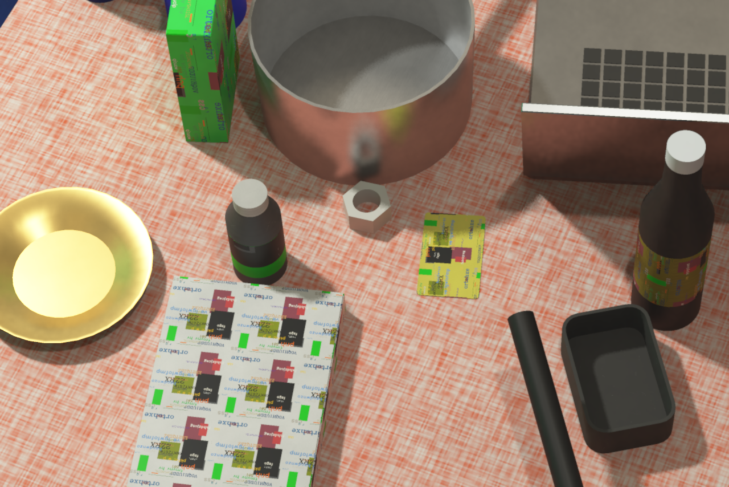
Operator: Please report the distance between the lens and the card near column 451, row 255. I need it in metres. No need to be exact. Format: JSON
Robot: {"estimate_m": 2}
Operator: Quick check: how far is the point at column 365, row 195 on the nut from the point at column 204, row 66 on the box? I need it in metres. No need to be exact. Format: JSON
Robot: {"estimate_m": 0.2}
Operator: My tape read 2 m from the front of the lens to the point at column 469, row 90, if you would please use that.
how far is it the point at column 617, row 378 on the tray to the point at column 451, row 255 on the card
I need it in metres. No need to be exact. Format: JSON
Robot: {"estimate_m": 0.2}
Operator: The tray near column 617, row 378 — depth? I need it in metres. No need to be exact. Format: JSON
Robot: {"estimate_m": 1.9}
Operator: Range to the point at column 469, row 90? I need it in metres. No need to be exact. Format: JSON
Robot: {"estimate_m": 2}
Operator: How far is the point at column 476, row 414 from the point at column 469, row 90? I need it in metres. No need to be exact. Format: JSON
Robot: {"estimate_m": 0.3}
